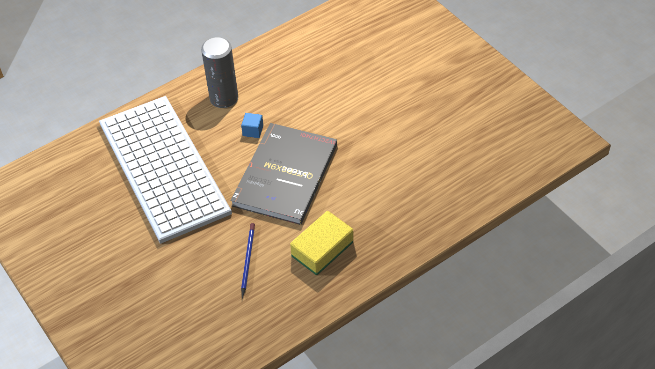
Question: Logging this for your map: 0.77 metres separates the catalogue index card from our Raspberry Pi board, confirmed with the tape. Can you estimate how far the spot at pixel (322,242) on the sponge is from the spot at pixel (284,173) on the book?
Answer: approximately 0.17 metres

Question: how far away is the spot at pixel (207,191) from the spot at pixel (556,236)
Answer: approximately 1.11 metres

